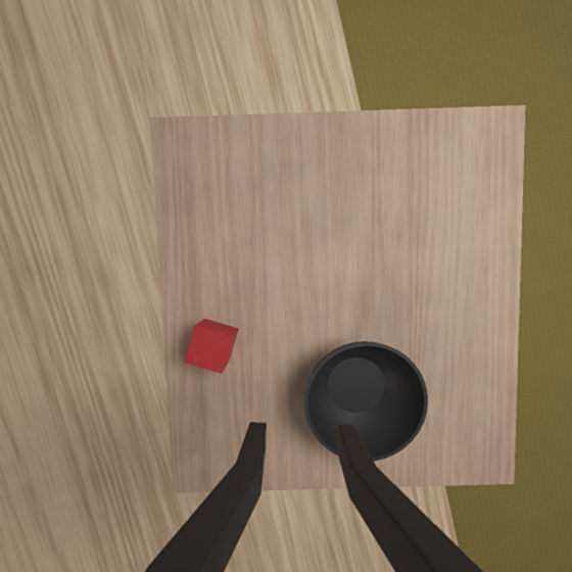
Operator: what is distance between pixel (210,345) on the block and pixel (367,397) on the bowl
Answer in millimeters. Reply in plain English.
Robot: In the real scene, pixel (210,345) on the block and pixel (367,397) on the bowl are separated by 150 millimetres, point to point.
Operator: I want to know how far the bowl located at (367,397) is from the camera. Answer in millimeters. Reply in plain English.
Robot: Seen from the camera, the bowl located at (367,397) lies at a depth of 275 millimetres.
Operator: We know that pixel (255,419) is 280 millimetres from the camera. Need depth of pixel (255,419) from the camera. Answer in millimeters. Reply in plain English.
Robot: Pixel (255,419) has a depth from the camera of 280 millimetres.
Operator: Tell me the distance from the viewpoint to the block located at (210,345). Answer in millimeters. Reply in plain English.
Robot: The block located at (210,345) has a depth from the camera of 242 millimetres.
